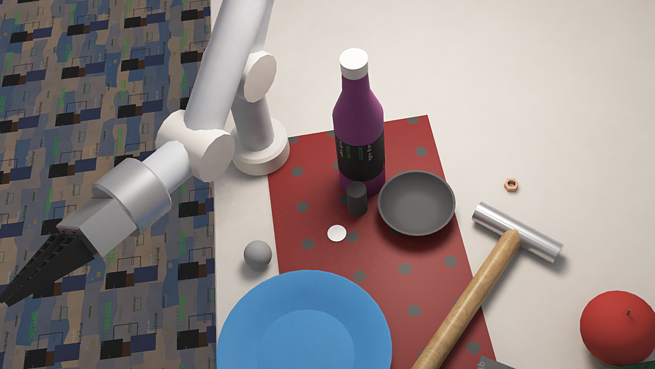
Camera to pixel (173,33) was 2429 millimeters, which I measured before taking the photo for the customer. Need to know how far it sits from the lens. 2429 millimeters from the camera.
